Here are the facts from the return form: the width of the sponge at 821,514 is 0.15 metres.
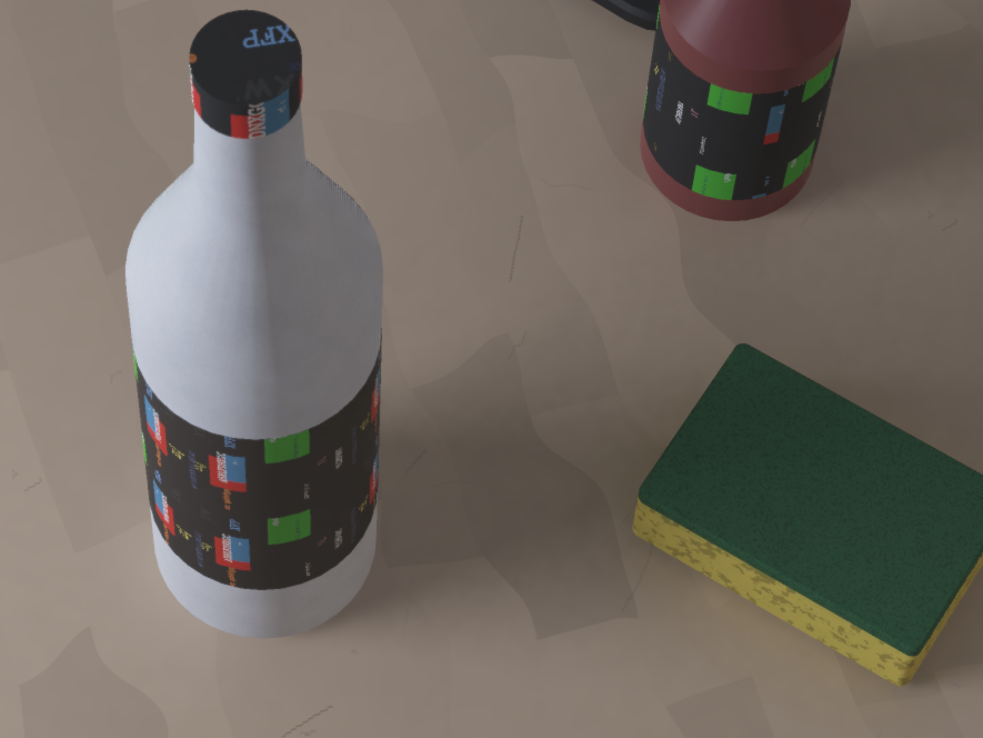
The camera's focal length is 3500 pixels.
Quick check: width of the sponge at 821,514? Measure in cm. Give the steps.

Real span ≈ 15.0 cm (from the question)
No estimate is needed, so the answer is 15.0 cm.
